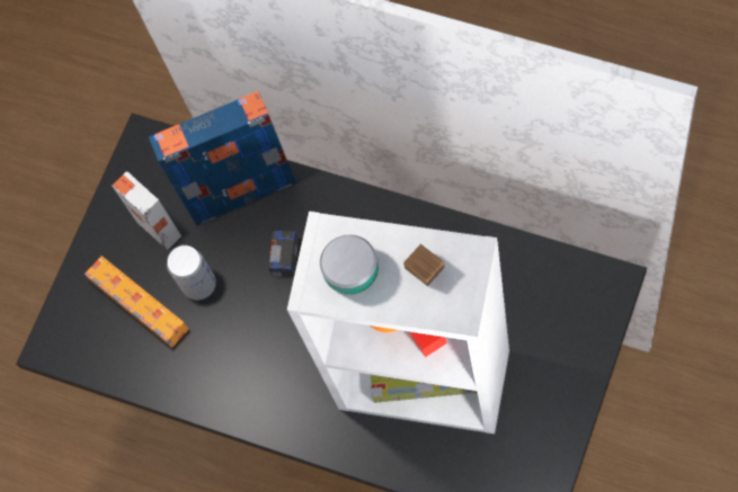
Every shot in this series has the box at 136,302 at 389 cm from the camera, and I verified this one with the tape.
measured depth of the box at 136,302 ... 389 cm
